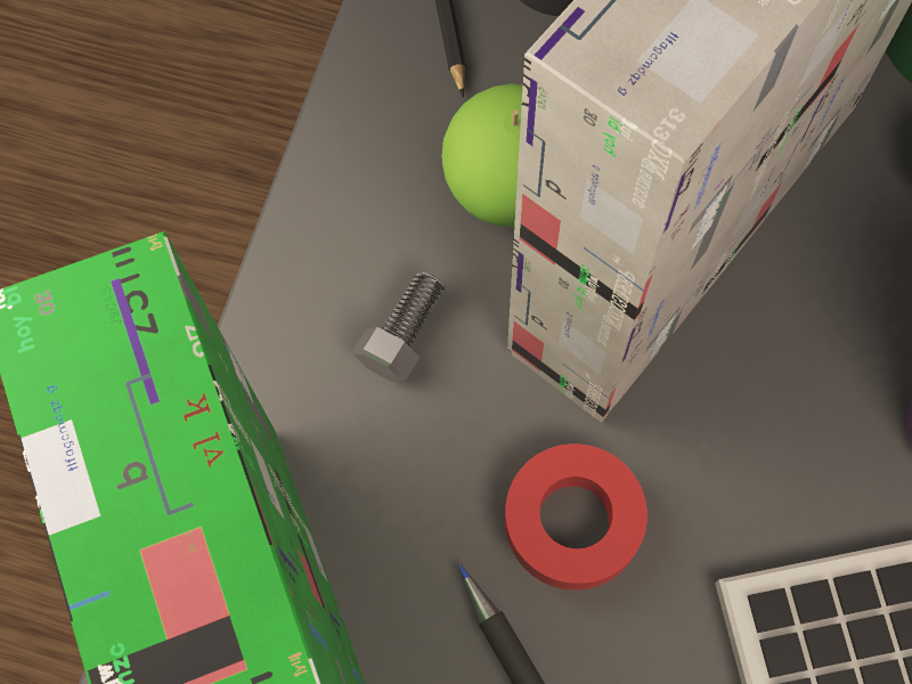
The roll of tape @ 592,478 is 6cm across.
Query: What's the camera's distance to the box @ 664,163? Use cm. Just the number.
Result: 36
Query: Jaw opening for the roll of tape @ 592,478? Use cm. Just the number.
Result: 6
